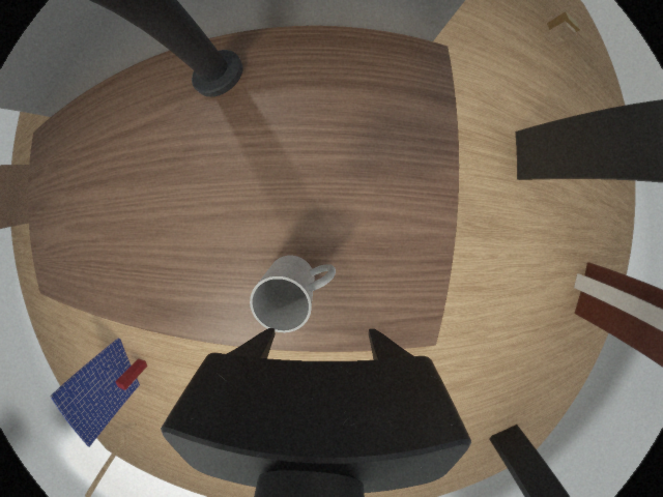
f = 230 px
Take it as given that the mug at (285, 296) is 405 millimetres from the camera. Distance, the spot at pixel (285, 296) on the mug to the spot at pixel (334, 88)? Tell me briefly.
It comes to 378 millimetres.

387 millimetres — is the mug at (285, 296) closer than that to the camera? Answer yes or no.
no

